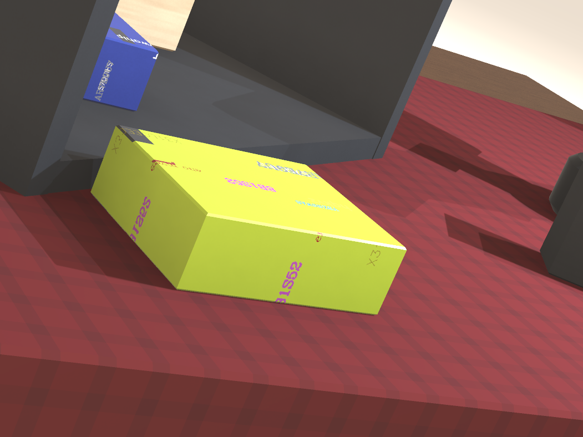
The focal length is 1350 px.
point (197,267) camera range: 448 mm
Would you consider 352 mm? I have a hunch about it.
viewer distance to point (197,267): 448 mm
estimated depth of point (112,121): 556 mm
